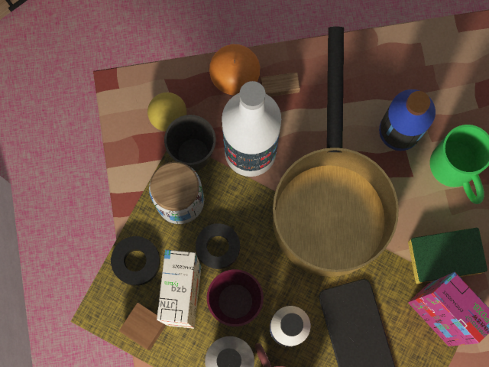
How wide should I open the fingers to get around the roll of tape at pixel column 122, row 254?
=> 68 mm
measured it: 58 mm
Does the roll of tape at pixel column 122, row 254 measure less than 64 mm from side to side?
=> yep
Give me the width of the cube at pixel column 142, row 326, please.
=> 42 mm
